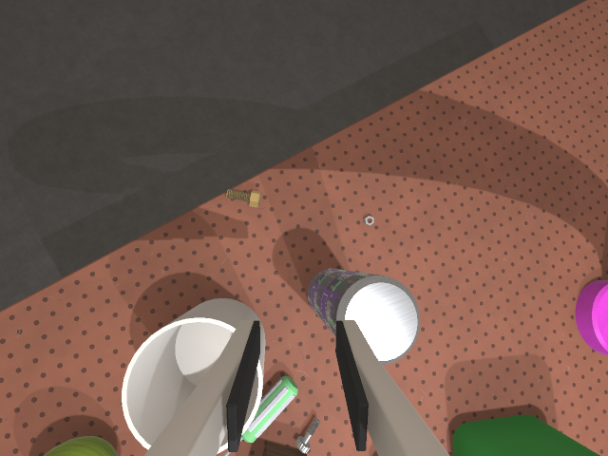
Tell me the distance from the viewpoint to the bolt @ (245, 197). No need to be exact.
approximately 28 cm
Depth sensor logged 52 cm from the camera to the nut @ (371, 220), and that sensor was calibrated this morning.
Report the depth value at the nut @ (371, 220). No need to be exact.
52 cm
